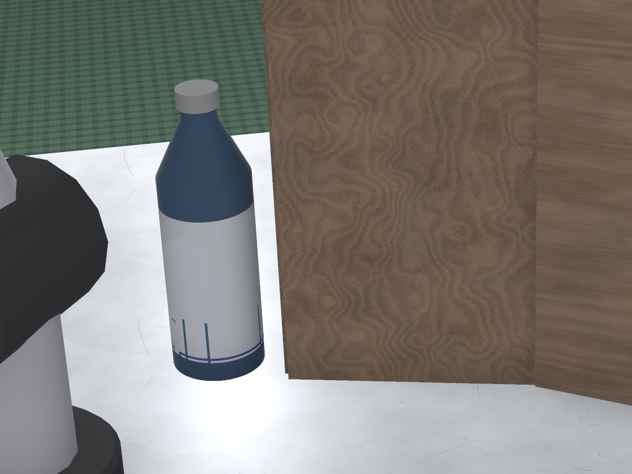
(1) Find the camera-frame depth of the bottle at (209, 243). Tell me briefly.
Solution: About 121 centimeters from the camera.
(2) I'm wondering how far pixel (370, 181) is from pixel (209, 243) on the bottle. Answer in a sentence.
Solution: That's roughly 12.1 centimeters.
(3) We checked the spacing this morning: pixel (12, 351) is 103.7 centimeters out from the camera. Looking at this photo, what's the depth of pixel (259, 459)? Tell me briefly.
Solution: 116.9 centimeters.
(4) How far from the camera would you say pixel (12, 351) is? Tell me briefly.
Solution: Based on your figure, 103.7 centimeters.
